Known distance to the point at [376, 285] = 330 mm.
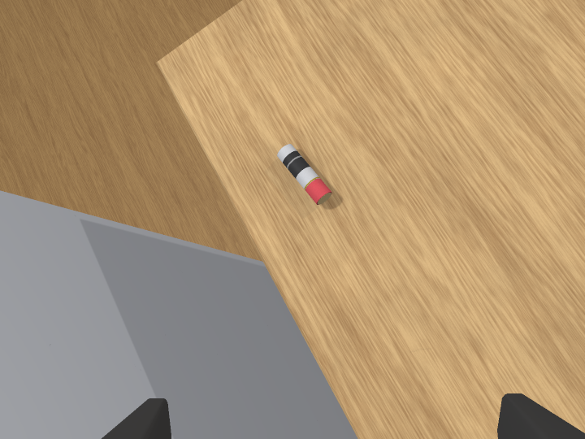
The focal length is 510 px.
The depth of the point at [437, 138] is 335 mm.
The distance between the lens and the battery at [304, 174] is 342 mm.
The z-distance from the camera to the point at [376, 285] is 330 mm.
